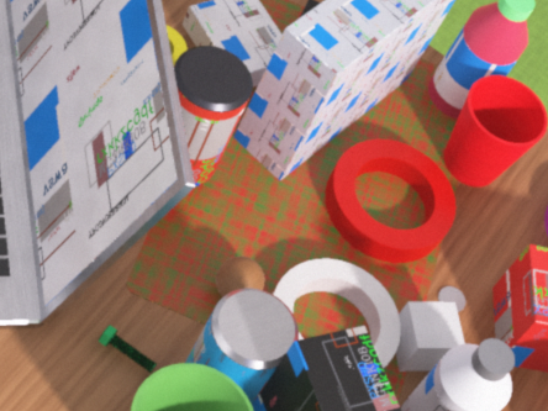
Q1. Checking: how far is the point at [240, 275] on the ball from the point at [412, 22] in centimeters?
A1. approximately 26.3 cm

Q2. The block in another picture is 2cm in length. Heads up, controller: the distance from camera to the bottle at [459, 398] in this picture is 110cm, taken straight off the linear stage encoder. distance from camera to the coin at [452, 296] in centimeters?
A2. approximately 125.9 cm

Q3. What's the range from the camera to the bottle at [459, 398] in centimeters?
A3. 110 cm

